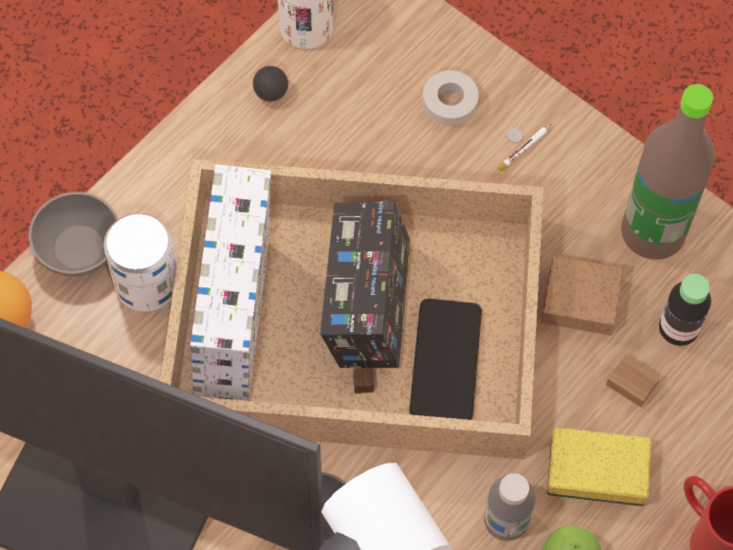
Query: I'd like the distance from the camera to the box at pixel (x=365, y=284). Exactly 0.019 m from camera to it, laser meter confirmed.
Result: 0.019 m can't be right. It looks like about 2.01 m.
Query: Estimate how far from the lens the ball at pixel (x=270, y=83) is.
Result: 2.19 m
